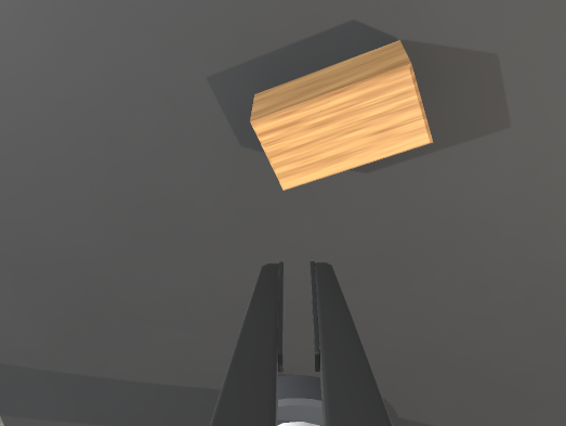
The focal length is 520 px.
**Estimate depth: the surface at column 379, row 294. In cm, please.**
30 cm

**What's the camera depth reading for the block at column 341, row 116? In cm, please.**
20.3 cm

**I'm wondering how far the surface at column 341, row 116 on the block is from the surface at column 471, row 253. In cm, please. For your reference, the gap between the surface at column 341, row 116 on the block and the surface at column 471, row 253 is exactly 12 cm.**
12 cm

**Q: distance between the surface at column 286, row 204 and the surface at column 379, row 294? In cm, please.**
7.9 cm

